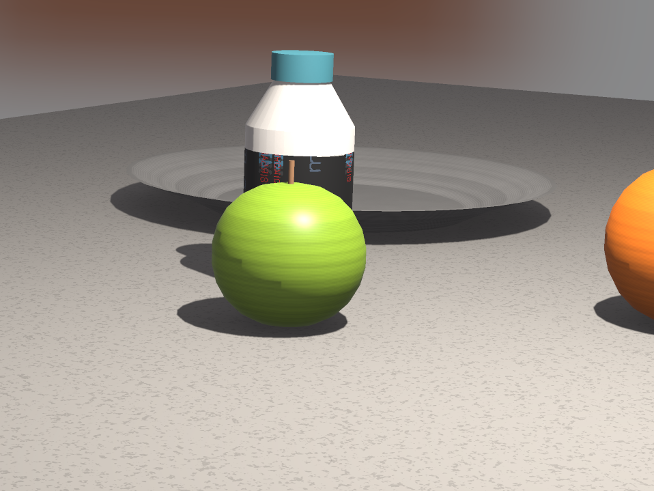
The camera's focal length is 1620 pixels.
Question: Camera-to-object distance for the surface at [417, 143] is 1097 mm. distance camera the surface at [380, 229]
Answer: approximately 763 mm

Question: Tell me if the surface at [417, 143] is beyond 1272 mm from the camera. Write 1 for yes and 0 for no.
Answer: 0

